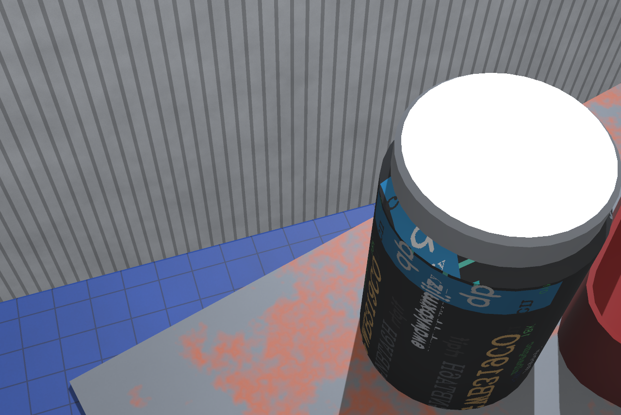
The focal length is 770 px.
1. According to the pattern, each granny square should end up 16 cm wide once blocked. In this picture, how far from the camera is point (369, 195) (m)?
1.032 m
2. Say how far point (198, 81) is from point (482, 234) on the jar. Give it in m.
0.59 m
